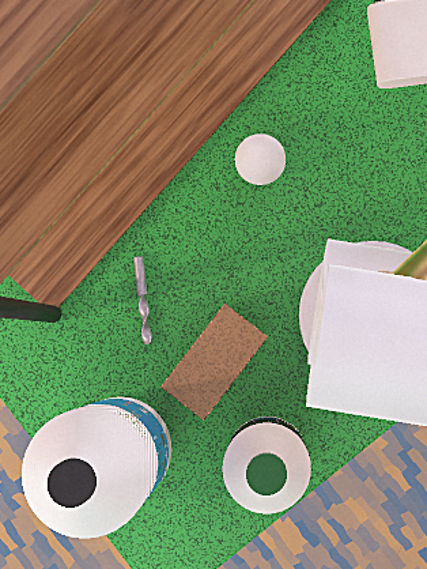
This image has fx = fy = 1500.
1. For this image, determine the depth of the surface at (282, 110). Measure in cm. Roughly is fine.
approx. 129 cm
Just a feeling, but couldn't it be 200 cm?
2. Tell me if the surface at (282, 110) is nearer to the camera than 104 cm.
nope
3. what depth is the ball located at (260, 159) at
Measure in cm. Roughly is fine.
approx. 124 cm
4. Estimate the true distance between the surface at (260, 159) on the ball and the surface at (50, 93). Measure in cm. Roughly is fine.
approx. 31 cm
